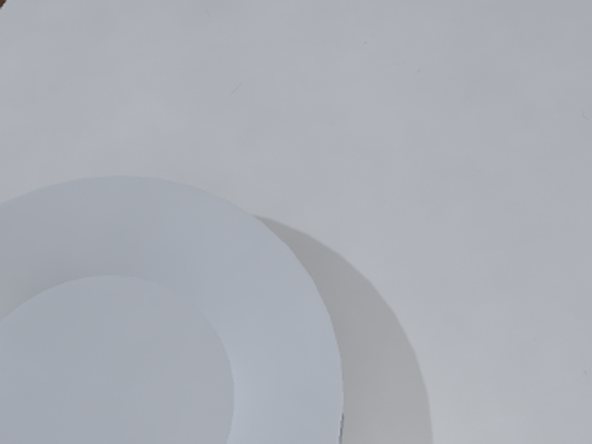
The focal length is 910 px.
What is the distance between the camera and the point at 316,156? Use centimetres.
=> 43.8
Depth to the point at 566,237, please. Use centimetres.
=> 40.6
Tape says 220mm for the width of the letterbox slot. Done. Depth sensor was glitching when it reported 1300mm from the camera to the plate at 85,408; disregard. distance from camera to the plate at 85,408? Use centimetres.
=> 38
